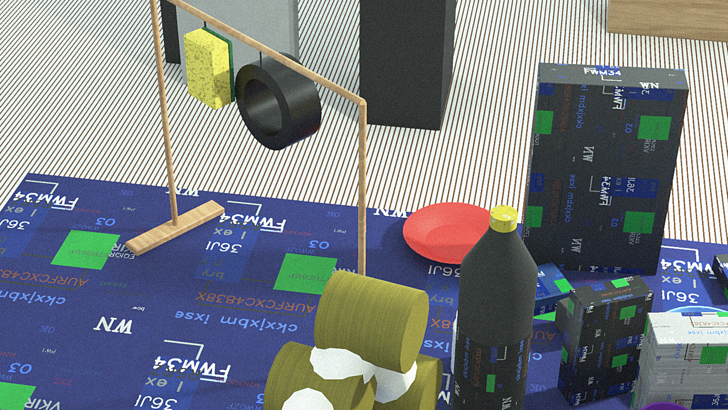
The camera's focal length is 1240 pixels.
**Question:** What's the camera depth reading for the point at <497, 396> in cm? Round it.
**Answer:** 146

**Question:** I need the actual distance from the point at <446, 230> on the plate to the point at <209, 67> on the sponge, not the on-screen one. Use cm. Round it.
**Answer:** 49

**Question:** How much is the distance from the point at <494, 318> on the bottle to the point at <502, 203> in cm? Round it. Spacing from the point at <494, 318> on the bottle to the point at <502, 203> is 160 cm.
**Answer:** 160

